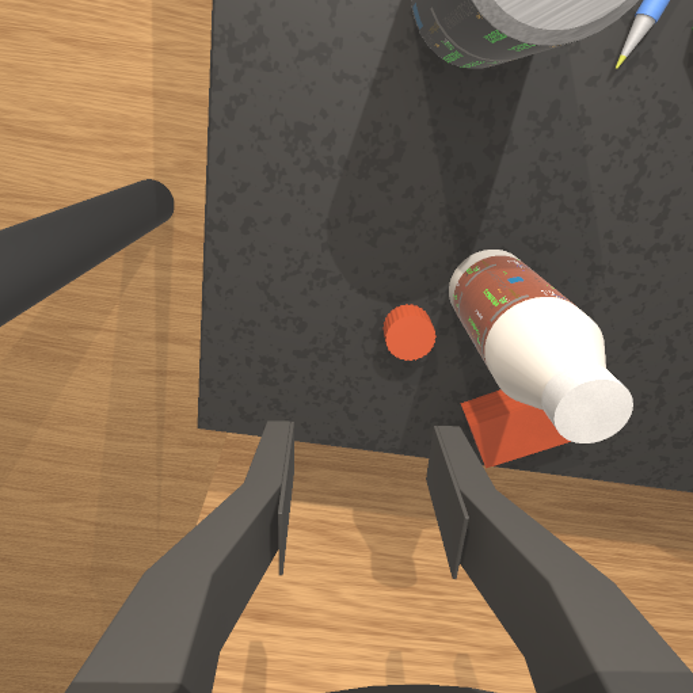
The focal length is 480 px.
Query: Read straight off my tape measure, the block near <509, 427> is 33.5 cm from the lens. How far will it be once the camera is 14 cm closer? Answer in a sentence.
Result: It works out to 19.5 cm.
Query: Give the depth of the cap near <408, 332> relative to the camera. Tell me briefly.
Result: 31.2 cm.
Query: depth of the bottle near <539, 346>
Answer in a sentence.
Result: It's 20.8 cm away.
